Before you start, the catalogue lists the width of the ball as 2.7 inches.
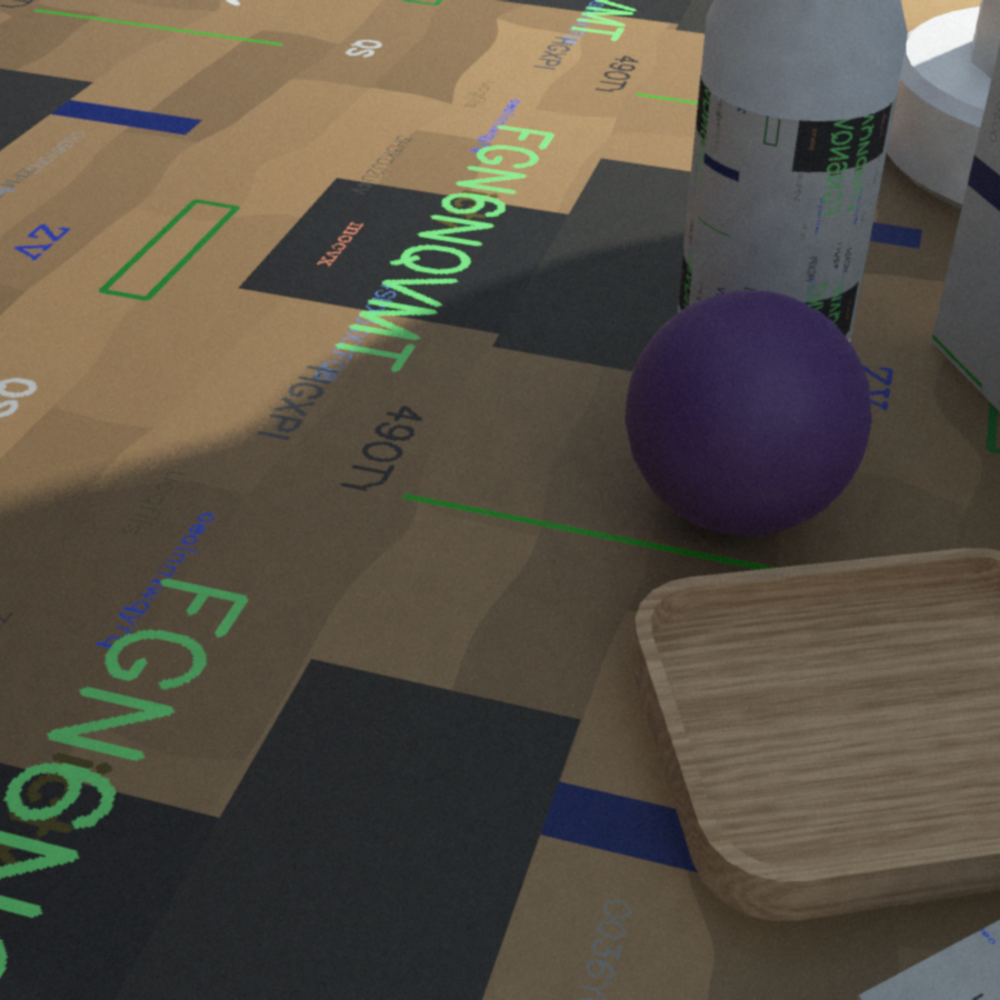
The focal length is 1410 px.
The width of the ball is 2.7 inches.
